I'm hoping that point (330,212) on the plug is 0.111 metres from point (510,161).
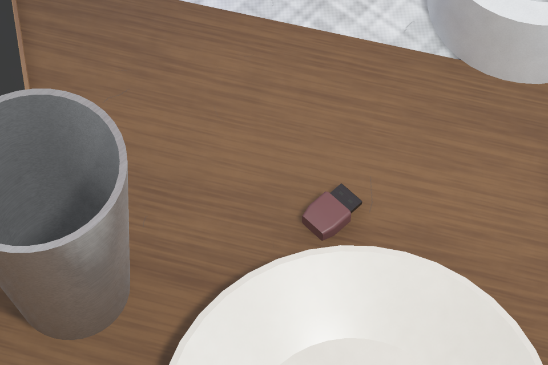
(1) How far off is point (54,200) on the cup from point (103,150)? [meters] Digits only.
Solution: 0.058
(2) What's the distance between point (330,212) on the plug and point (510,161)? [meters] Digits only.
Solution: 0.096
